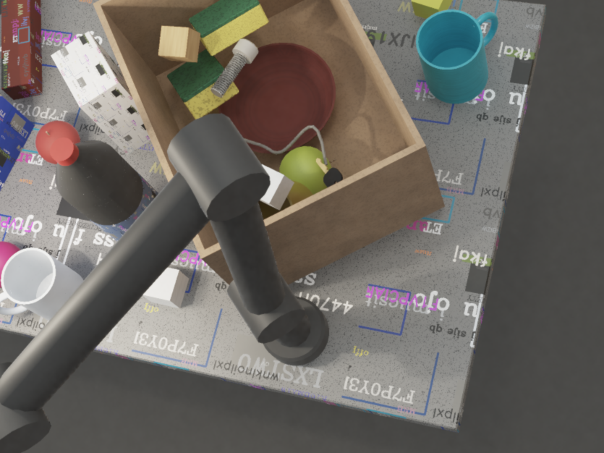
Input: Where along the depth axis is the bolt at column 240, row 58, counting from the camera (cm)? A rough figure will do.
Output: Approximately 154 centimetres
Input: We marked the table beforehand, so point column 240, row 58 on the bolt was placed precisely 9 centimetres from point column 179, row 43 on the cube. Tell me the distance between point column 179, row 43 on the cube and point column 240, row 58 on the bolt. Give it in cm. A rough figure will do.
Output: 9 centimetres
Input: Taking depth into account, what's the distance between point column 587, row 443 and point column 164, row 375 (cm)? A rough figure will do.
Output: Approximately 83 centimetres
